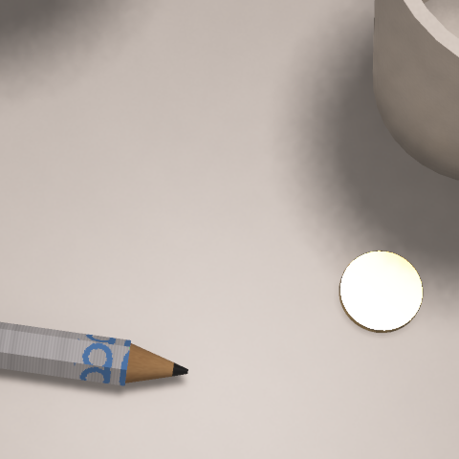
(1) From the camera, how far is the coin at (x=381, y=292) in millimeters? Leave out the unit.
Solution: 496
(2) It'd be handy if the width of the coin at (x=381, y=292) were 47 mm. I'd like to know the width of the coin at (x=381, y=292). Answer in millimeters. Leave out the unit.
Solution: 19
